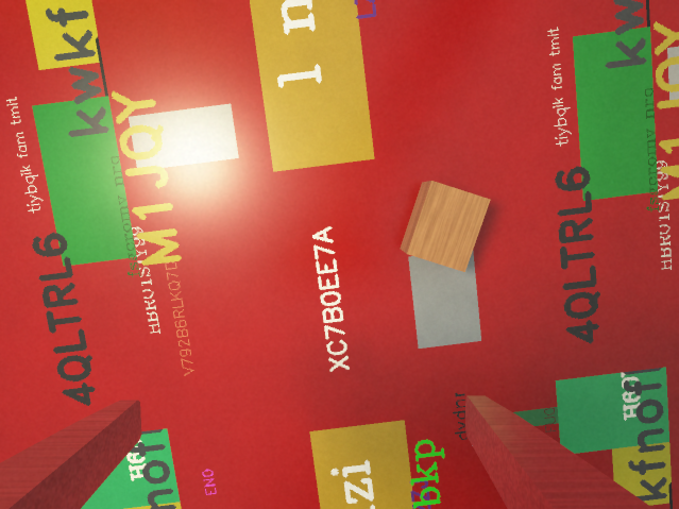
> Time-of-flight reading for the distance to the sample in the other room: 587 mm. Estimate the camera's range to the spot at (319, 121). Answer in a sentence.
The distance from the camera to the spot at (319, 121) is 227 mm.
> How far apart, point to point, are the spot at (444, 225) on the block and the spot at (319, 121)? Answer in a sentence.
In the real scene, the spot at (444, 225) on the block and the spot at (319, 121) are separated by 78 mm, point to point.
